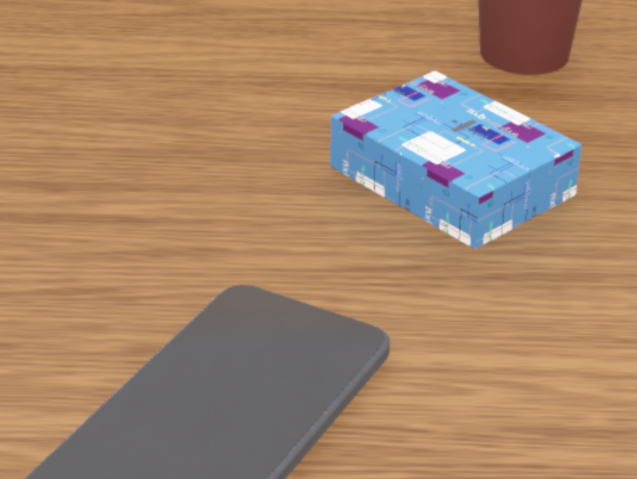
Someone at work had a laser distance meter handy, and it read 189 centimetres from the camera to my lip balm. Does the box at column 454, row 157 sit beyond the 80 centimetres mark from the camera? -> No.
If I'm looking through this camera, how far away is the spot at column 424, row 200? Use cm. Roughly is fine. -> Estimated at 67 centimetres.
